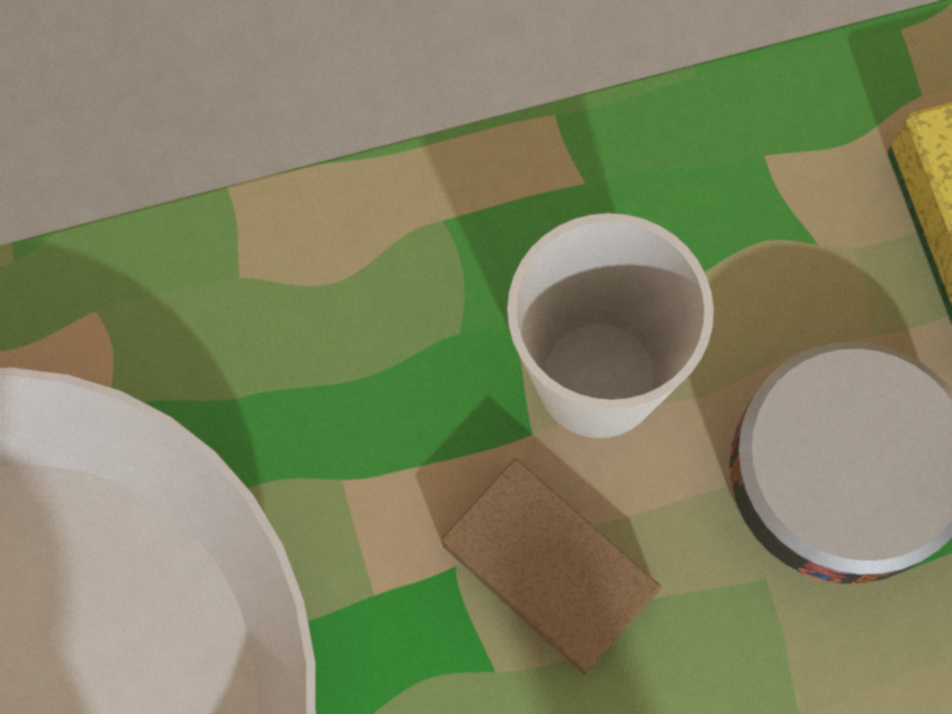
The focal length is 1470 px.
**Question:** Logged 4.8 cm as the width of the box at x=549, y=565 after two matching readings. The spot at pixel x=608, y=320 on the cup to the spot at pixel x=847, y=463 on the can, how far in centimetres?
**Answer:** 12.2

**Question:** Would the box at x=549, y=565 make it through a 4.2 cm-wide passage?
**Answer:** No

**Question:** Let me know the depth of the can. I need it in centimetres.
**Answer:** 59.4

